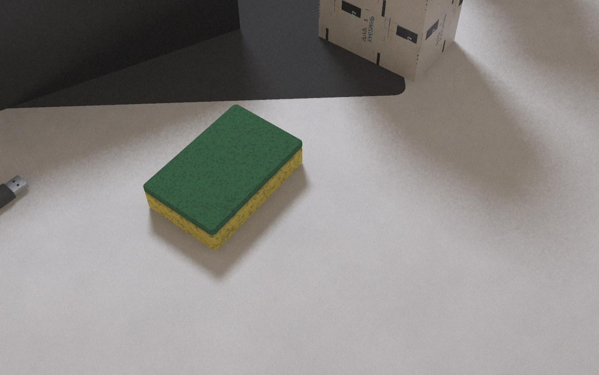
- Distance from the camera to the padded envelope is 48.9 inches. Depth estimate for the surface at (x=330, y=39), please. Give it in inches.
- 24.1 inches
